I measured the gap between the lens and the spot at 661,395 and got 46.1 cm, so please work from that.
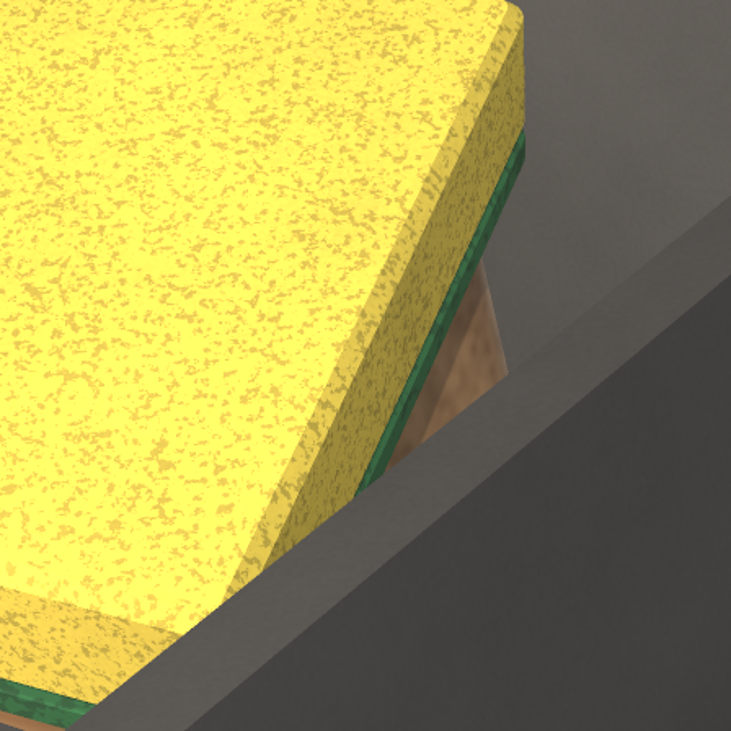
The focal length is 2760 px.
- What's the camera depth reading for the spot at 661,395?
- 46.1 cm
